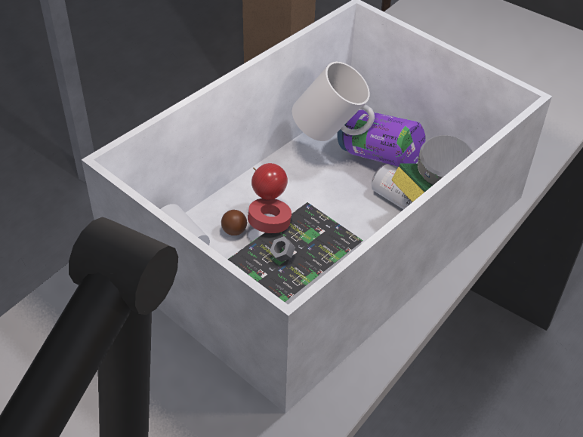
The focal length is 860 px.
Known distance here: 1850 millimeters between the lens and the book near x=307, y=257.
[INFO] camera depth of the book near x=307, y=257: 1850 millimeters
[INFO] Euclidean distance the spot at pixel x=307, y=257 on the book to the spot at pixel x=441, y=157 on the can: 359 millimeters
